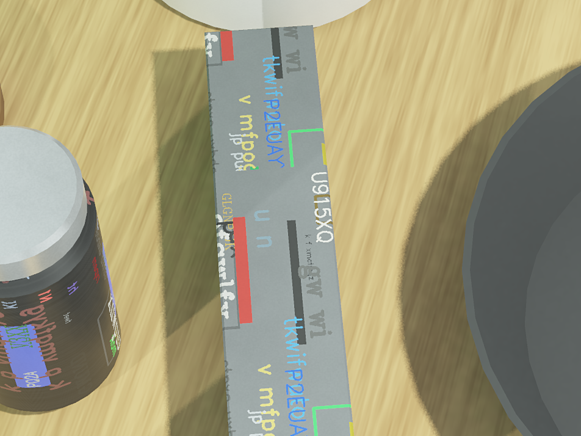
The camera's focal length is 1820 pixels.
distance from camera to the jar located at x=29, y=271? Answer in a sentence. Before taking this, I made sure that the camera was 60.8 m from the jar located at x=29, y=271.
That 60.8 m doesn't fit this picture. I'd estimate 60.8 centimetres.
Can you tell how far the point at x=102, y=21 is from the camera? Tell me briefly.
About 79.4 centimetres from the camera.
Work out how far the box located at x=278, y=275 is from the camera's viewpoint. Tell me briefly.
Close to 67.8 centimetres.
